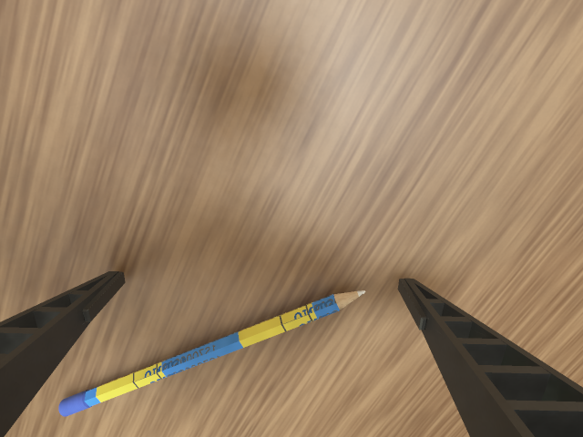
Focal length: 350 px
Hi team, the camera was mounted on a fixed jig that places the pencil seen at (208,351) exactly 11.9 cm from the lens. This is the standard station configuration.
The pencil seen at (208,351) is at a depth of 11.9 cm.
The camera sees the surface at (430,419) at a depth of 14.2 cm.
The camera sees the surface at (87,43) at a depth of 8.8 cm.
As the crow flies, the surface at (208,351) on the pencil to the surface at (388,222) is 7.5 cm.
